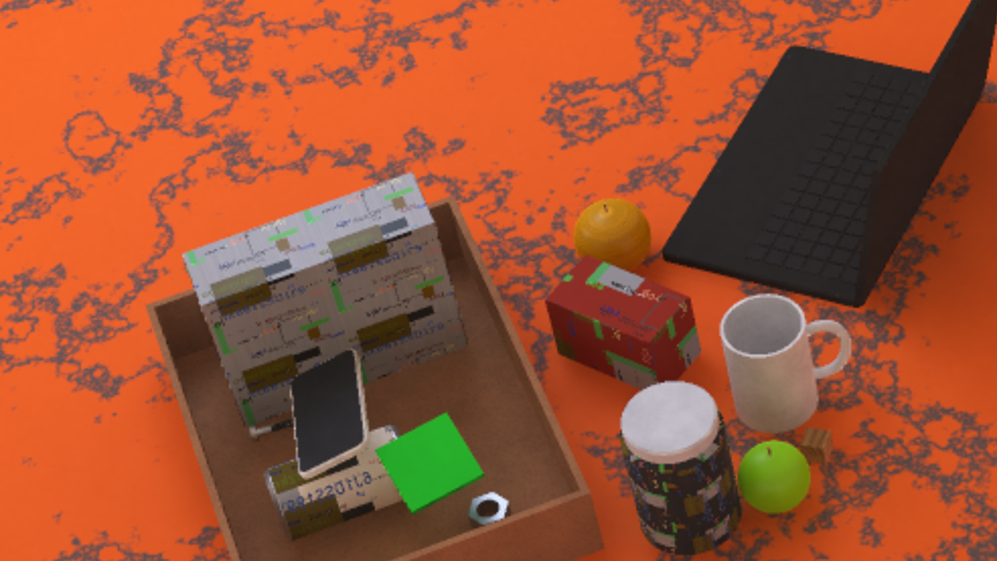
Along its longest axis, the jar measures 0.15 metres.
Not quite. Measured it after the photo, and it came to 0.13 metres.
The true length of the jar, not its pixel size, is 0.13 metres.
